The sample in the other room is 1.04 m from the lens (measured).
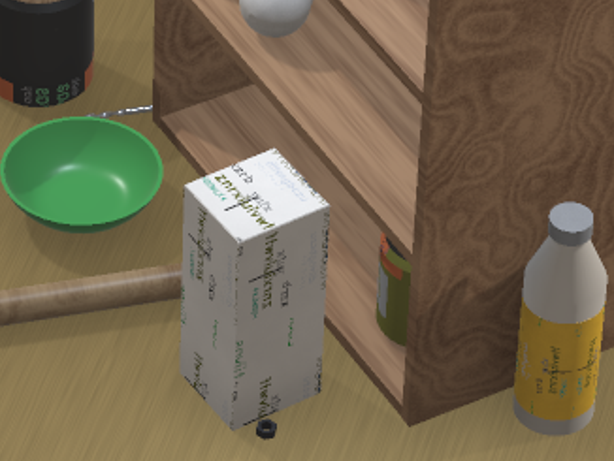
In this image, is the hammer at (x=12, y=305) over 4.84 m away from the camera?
Nope
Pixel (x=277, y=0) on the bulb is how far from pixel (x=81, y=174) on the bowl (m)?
Roughly 0.24 m
